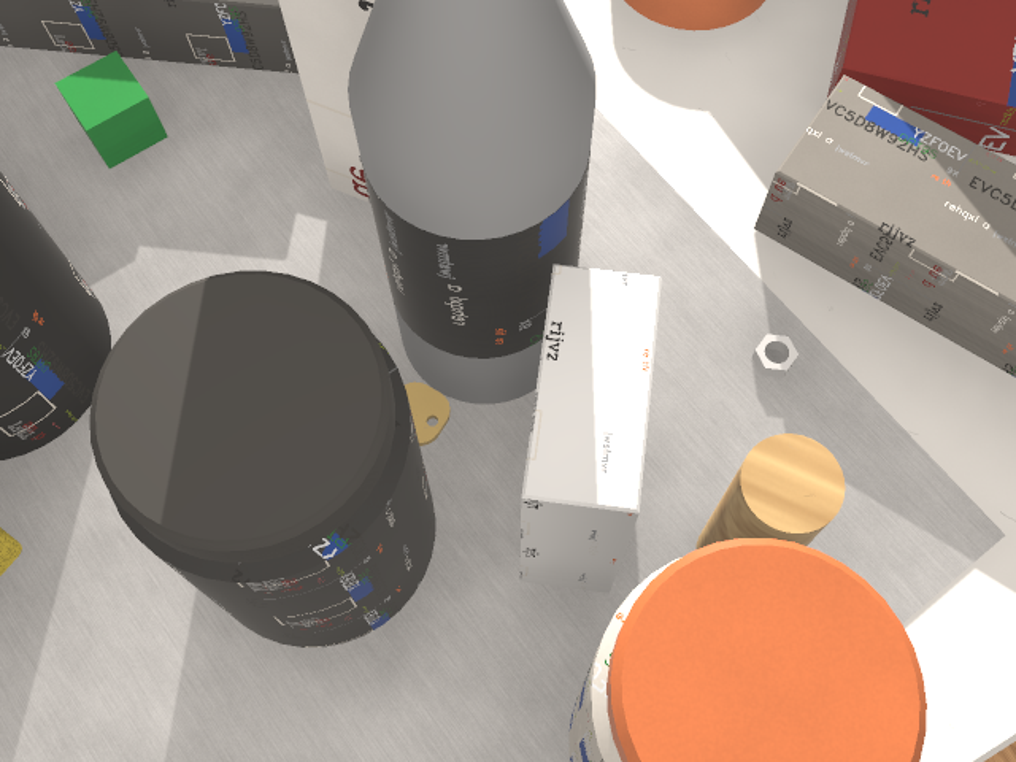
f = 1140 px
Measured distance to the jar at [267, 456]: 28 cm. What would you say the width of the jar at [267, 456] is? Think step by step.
Depth ≈ 28.0 cm (as stated)
Edge pixels: (132, 531), (407, 393)
Span in pixels = √((407 − 132)² + (531 − 393)²) = 308 px
Real span = depth × span in pixels ÷ focal length = 28.0 × 308 ÷ 1140 = 7.6 cm
